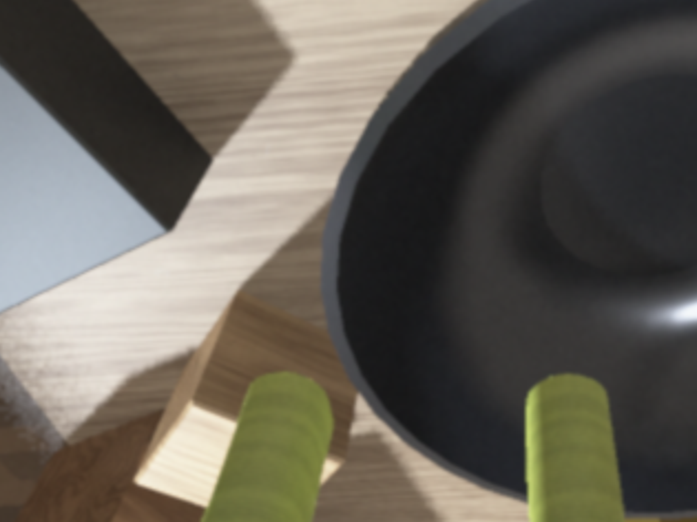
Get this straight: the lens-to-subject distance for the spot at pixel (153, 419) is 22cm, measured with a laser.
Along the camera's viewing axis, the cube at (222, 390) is 16cm out.
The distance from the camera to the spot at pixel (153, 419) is 22cm.
